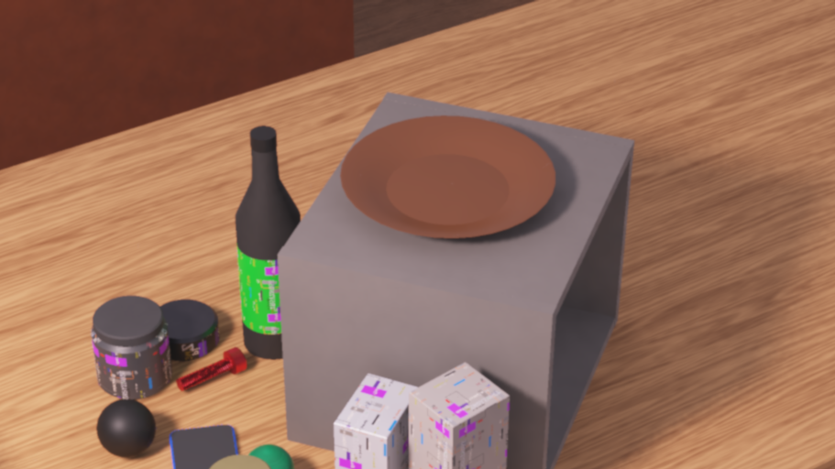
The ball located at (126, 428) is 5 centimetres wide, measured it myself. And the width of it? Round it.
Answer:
5 centimetres
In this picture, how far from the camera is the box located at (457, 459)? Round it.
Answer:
153 centimetres
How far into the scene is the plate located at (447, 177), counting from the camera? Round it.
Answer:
167 centimetres
